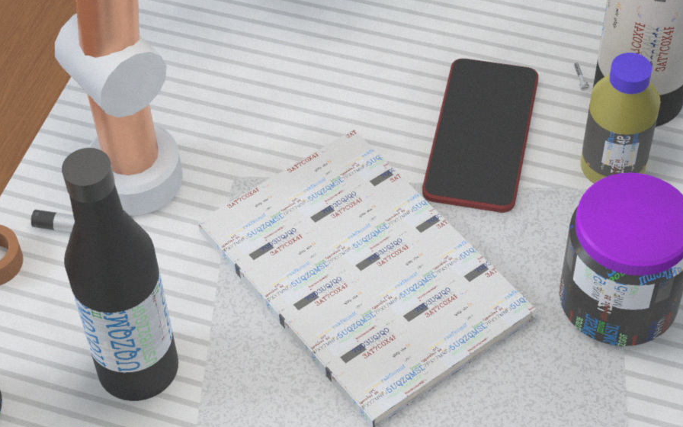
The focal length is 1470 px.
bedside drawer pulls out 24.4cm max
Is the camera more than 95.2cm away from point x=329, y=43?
Yes
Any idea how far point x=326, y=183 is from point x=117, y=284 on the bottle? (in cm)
26cm
